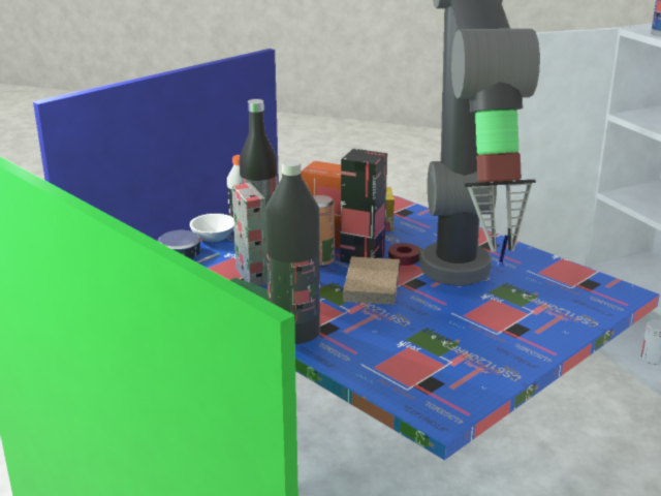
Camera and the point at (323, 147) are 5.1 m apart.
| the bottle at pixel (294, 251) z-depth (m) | 1.66 |
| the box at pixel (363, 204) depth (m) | 1.97 |
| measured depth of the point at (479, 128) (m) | 1.55 |
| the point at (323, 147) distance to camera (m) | 5.1 |
